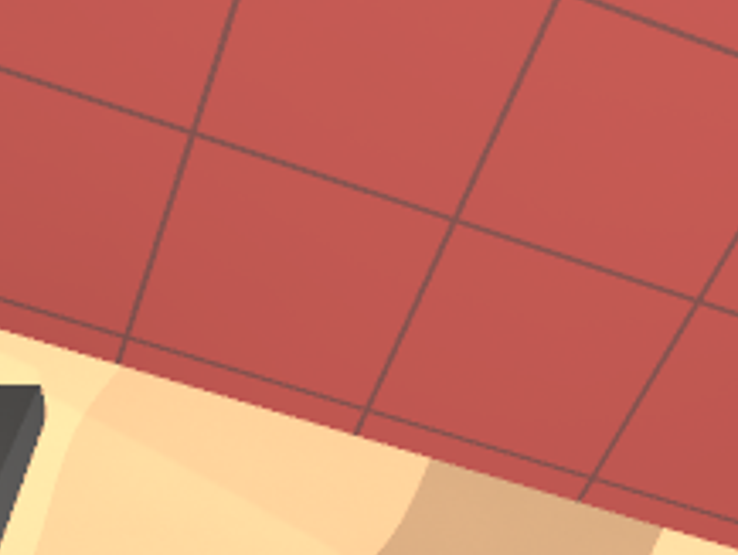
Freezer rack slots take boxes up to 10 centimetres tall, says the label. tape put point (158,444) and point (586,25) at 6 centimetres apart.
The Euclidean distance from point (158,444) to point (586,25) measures 6 centimetres.
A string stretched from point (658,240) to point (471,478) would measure 3 centimetres.
